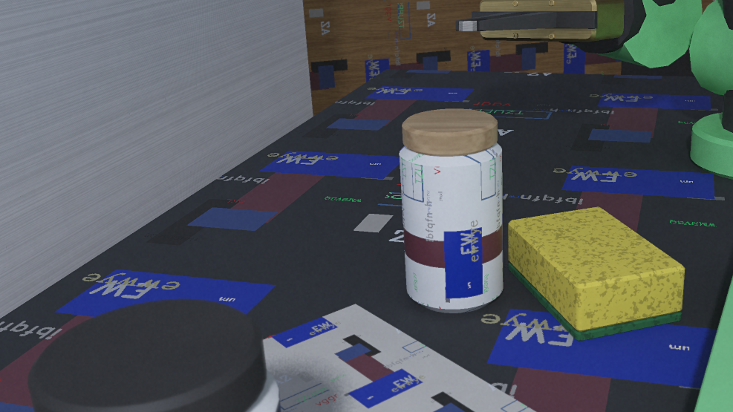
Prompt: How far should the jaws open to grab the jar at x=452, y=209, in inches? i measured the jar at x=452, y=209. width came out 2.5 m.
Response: That 2.5 m doesn't fit this picture. I'd estimate 2.5in.

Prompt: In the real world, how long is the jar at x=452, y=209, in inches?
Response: 5.1in

